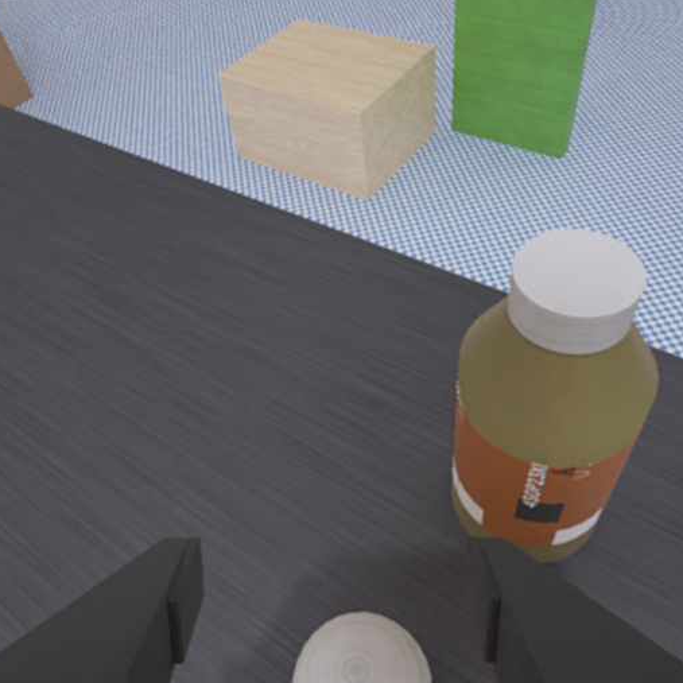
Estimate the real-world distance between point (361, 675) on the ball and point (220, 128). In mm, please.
2090
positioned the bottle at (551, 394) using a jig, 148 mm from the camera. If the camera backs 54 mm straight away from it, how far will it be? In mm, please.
202
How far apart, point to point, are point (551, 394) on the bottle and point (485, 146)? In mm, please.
1724
